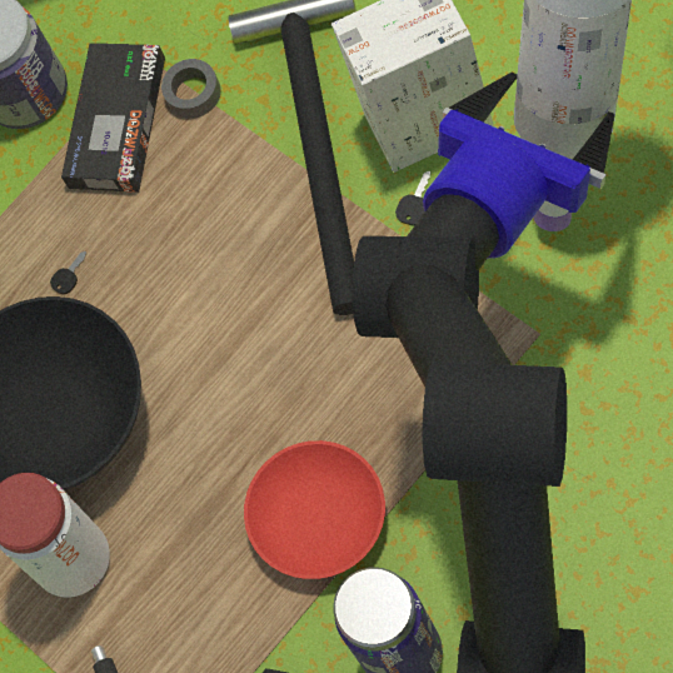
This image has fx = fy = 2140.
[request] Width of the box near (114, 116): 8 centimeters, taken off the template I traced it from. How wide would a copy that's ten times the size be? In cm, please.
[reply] 80
